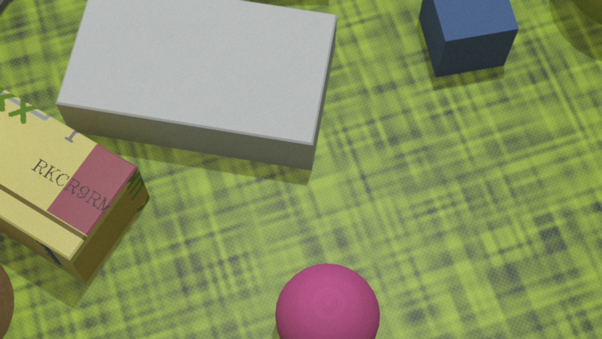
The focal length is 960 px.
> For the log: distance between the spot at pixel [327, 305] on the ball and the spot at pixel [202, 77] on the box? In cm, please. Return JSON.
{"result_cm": 11.5}
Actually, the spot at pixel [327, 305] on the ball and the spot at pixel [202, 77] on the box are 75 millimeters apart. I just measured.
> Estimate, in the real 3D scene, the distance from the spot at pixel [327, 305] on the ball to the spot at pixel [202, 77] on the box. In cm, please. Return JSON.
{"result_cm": 7.5}
